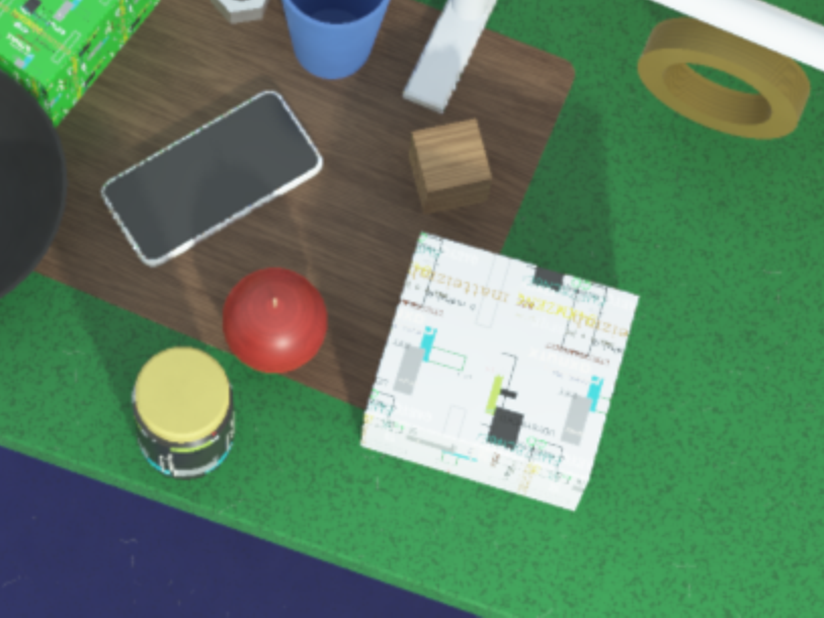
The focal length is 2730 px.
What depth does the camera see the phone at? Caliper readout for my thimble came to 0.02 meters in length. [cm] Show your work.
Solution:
True size ~ 14.3 cm
Opposite edges: (122, 229), (301, 125)
Size in the image = sqrt((301 - 122)**2 + (229 - 125)**2) = 207 px
Distance = focal length * true size / size in the image = 2730 * 14.3 / 207 = 188.6 cm
